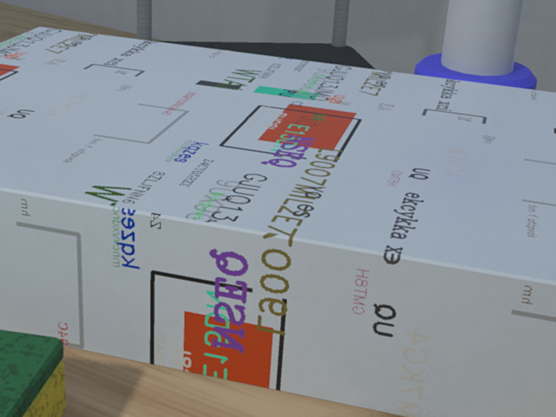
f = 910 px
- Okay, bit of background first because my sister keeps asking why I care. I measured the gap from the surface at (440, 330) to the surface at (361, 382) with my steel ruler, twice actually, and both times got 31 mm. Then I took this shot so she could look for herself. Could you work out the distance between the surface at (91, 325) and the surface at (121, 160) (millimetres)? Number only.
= 57
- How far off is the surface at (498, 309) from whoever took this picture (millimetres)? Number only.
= 255
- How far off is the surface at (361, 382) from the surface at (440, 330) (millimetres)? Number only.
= 31
